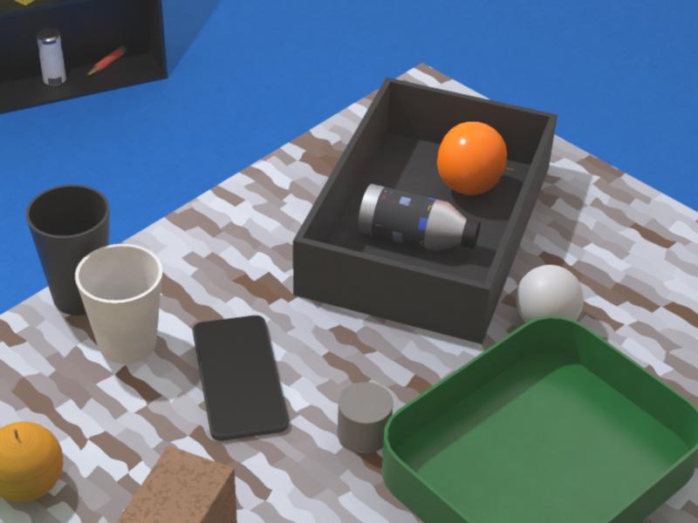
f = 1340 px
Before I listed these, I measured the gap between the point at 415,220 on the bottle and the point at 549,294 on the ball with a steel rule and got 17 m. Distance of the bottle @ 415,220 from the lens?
139 centimetres or so.

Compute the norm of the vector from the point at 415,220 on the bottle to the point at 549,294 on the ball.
Roughly 17 centimetres. The 17 m figure must have the wrong number or unit.

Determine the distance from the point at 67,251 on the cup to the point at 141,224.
Just about 160 centimetres.

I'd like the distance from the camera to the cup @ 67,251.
Close to 127 centimetres.

